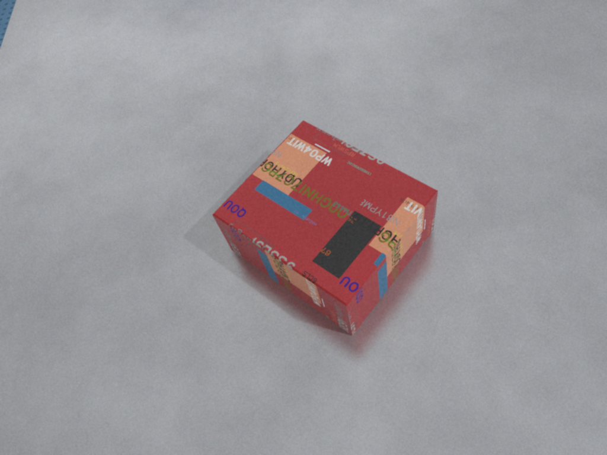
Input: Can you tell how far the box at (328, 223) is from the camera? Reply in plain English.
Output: Approximately 24.8 cm.
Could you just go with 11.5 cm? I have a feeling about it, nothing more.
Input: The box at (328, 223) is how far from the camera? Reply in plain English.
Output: The box at (328, 223) sits about 24.8 cm away.
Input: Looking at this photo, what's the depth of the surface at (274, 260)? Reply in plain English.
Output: It's roughly 24.9 cm from the lens.
